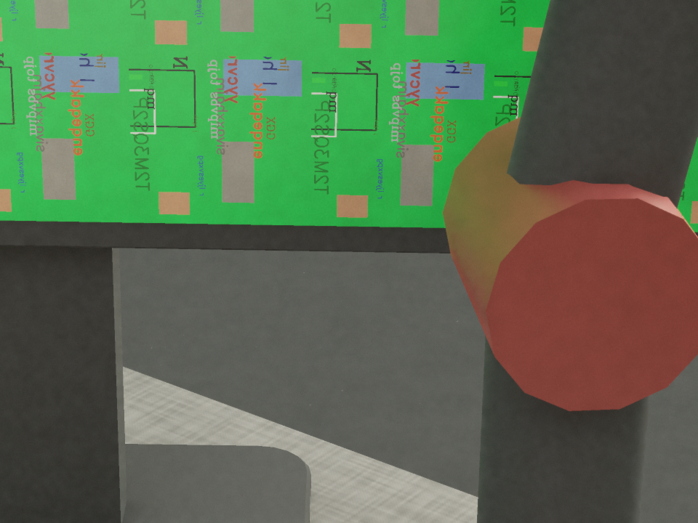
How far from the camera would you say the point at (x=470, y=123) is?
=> 83.4cm
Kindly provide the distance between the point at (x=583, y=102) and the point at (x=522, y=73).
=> 14.6cm
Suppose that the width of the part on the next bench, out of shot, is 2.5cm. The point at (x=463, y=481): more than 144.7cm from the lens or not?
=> yes
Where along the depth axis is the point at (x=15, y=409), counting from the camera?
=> 89.8cm
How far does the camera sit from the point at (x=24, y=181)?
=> 84.5cm
